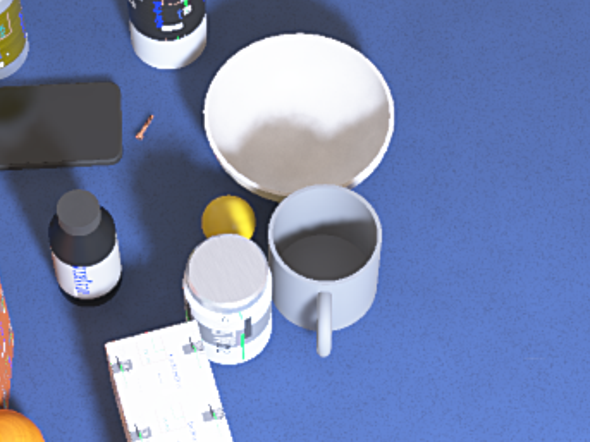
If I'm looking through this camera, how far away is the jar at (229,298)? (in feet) 4.6 ft.
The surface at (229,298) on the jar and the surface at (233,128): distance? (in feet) 0.7 ft.
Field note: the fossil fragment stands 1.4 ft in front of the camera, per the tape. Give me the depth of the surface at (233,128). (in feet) 5.2 ft.
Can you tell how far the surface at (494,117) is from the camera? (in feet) 5.2 ft.
